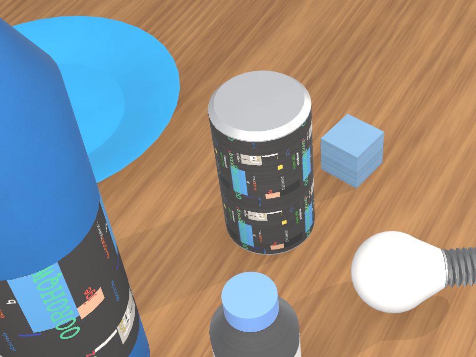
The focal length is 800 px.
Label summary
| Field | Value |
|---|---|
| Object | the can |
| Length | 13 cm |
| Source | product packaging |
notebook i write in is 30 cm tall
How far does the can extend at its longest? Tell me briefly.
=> 13 cm end to end.
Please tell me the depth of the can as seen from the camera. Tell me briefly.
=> 49.1 cm from the camera.
